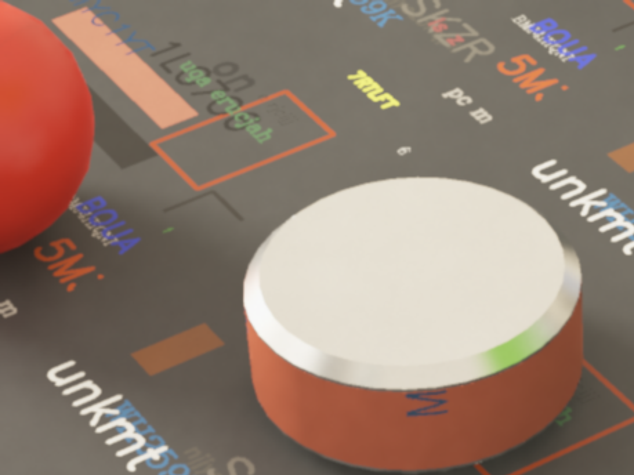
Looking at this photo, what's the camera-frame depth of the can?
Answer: around 30.1 inches
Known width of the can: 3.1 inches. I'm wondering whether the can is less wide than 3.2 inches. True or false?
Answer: true
